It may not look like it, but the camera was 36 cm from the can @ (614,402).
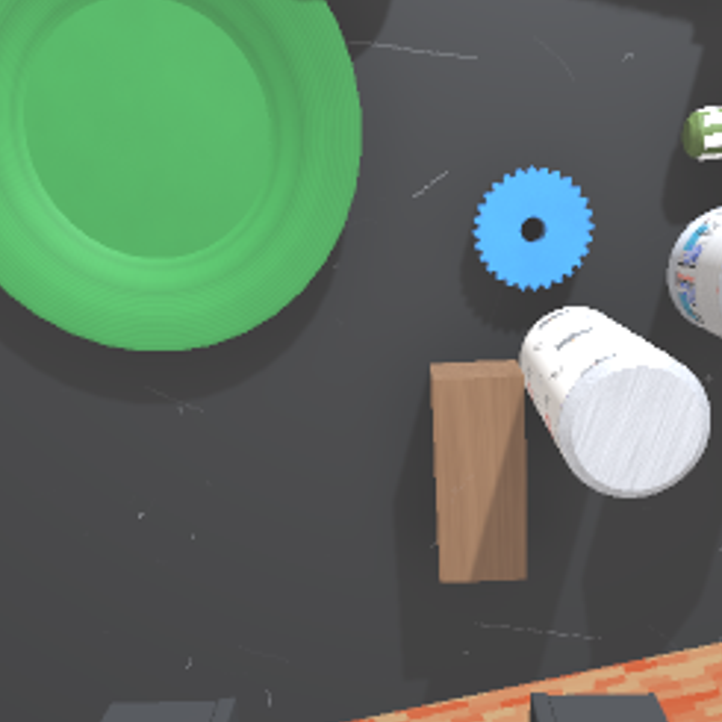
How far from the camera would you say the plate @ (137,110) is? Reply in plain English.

The camera sees the plate @ (137,110) at a depth of 52.1 cm.

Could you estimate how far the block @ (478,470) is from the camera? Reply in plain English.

Seen from the camera, the block @ (478,470) lies at a depth of 49.7 cm.

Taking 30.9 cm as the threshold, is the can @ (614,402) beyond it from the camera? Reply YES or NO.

YES

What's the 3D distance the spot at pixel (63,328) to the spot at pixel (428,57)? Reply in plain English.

Measured point to point, the spot at pixel (63,328) and the spot at pixel (428,57) are 27.7 cm apart.

